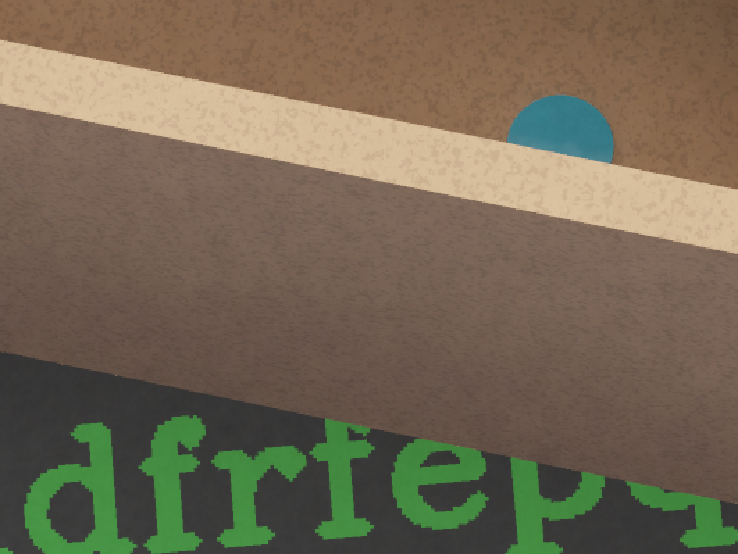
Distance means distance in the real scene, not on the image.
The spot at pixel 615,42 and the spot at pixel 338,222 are 16.3 centimeters apart.
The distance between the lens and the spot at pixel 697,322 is 91.9 centimeters.
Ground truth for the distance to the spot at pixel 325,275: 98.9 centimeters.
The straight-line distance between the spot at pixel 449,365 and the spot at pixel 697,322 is 8.1 centimeters.
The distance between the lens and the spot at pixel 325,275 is 98.9 centimeters.
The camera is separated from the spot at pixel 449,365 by 103.2 centimeters.
